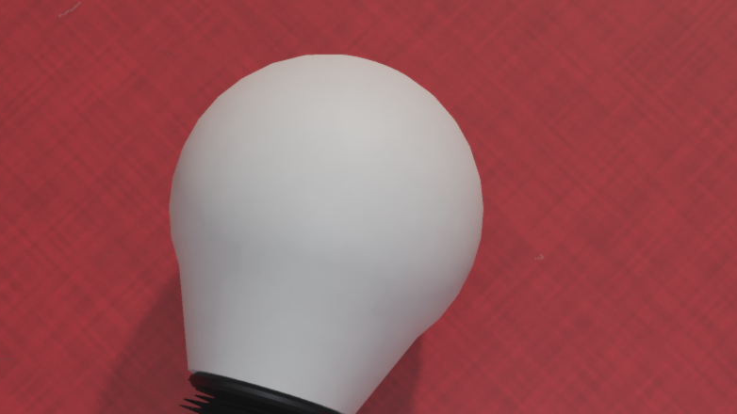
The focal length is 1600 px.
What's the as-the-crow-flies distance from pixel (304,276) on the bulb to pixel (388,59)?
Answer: Somewhere around 0.065m.
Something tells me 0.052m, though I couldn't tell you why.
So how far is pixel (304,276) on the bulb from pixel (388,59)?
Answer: 0.065m or so.
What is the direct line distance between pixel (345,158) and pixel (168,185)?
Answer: I'd say 0.06m.
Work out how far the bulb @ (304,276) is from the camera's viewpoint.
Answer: That's 0.23m.
